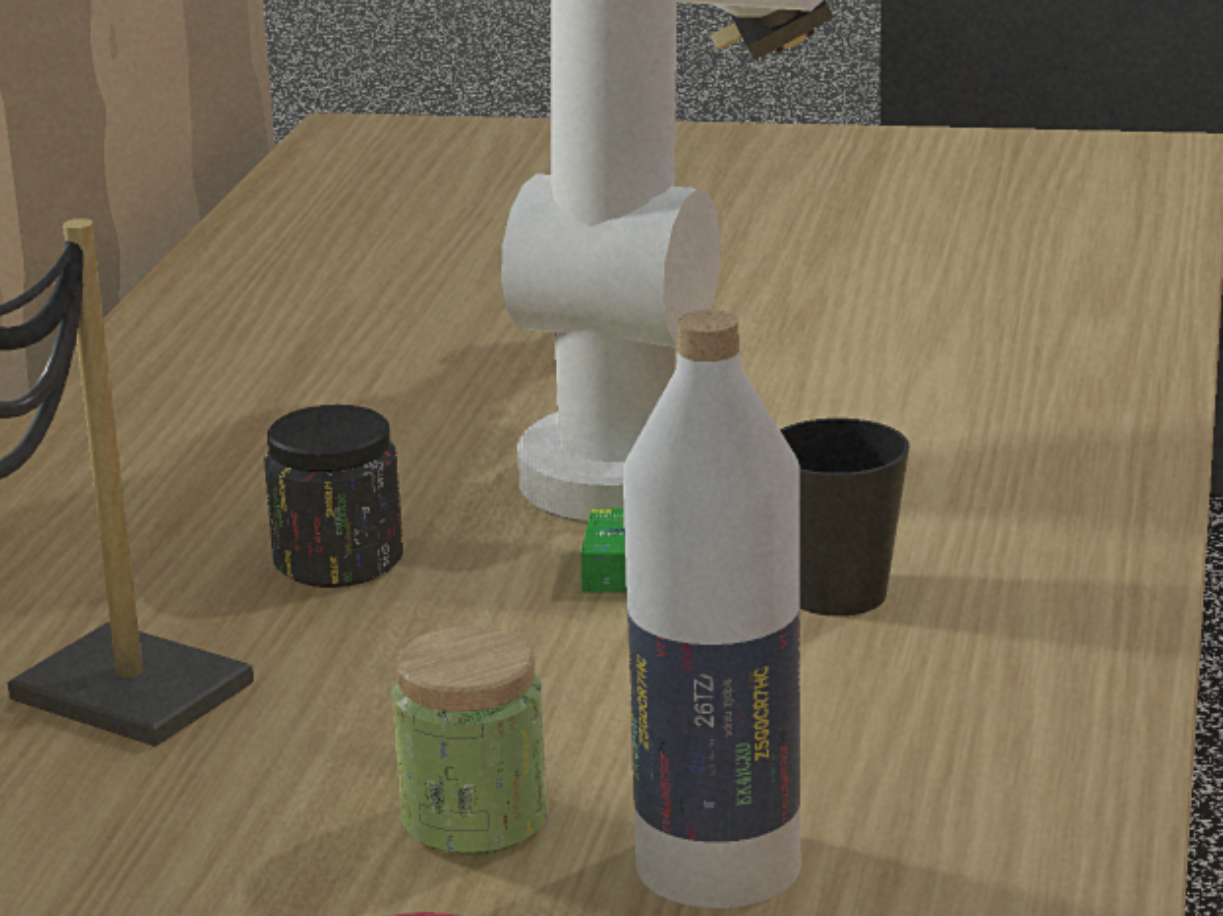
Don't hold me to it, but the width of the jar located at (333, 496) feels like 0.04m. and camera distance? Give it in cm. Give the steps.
Actual size ~ 8.5 cm
Endpoints: (267, 501), (398, 490)
Apparent size = sqrt((398 - 267)**2 + (501 - 490)**2) = 131 px
Focal length ~ 2880 px
Depth = focal length * actual size / apparent size = 2880 * 8.5 / 131 = 186.9 cm
